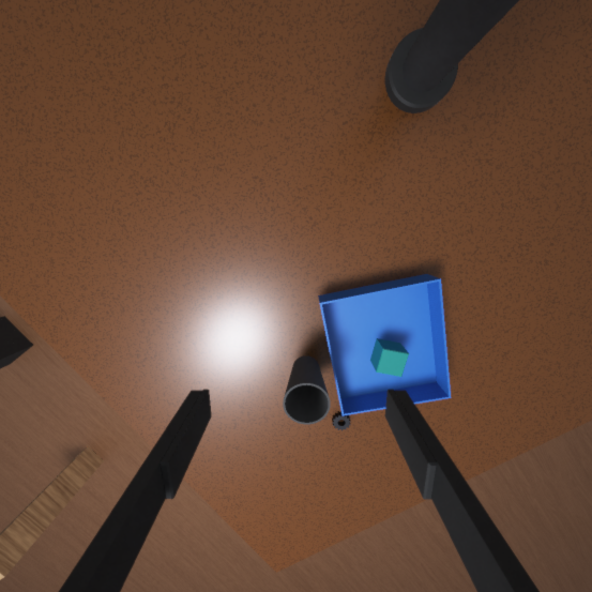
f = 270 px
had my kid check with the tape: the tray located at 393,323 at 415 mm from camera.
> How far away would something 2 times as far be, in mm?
830 mm
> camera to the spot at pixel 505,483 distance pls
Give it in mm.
1311 mm
